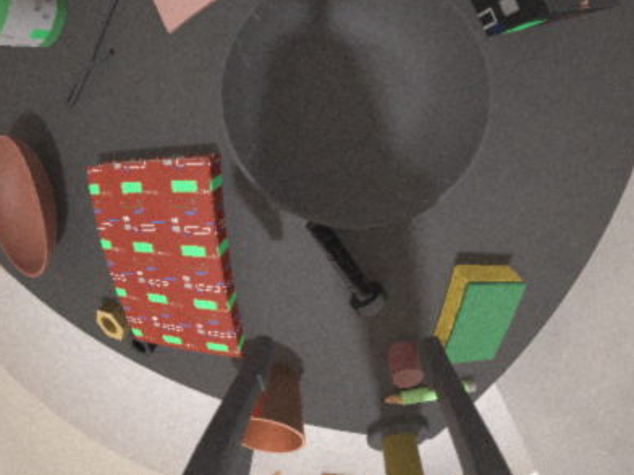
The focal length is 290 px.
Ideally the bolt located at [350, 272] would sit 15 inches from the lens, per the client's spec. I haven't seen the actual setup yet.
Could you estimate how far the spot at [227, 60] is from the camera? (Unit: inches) Its depth is about 6 inches.
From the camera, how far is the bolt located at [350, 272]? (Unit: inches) Looks like 8 inches.
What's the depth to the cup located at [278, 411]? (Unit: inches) It's 9 inches away.
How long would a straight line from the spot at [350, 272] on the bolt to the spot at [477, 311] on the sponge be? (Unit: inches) I get 4 inches.
